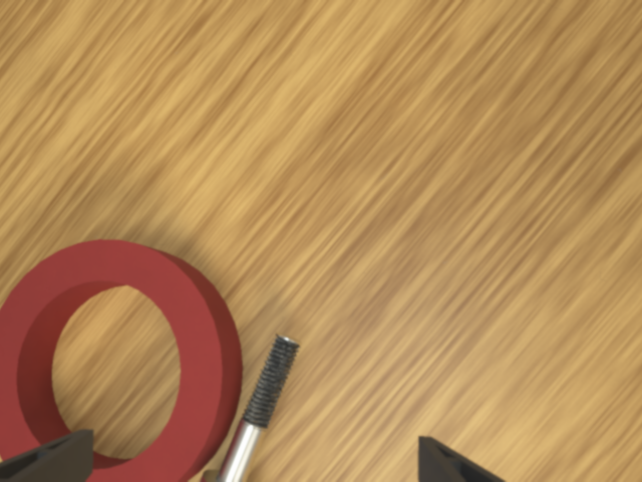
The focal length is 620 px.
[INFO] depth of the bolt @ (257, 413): 24.1 cm
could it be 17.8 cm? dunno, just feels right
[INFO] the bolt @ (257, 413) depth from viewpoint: 24.1 cm
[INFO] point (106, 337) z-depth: 27.8 cm
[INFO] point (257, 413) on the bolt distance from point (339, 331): 4.7 cm
